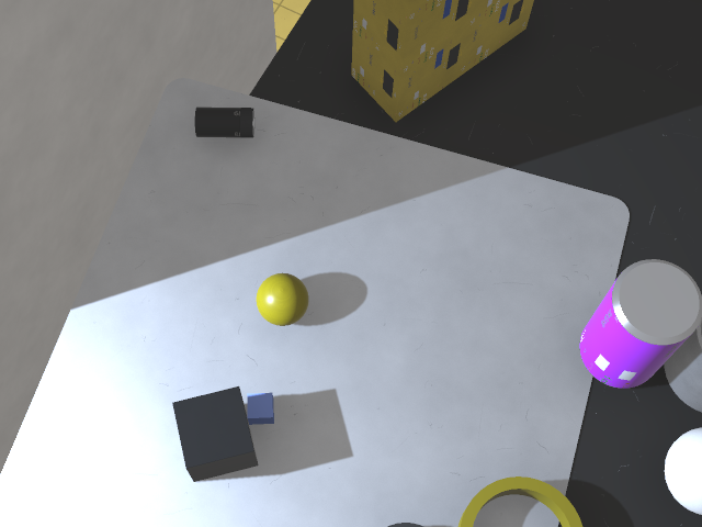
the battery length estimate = 5 cm.
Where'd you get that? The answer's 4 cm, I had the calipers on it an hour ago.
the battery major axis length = 4 cm.
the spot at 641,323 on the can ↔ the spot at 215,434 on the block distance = 25 cm.
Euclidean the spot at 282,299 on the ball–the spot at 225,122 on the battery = 14 cm.
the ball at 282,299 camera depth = 70 cm.
